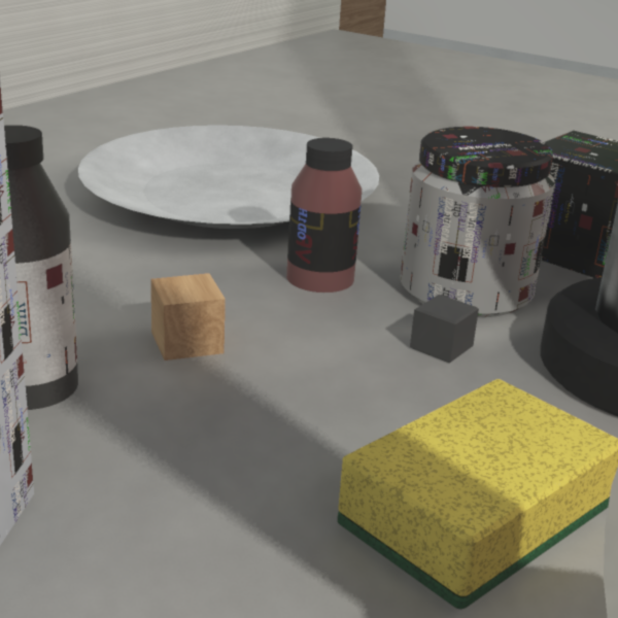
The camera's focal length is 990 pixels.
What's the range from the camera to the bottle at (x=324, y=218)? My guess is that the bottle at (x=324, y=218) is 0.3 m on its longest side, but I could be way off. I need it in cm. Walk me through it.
Physical span ≈ 10.2 cm
Edge pixels: (318, 292), (330, 138)
Span in pixels = √((330 - 318)² + (292 - 138)²) = 154 px
Distance from the camera = focal length · physical span / span in pixels = 990 · 10.2 / 154 = 65.6 cm
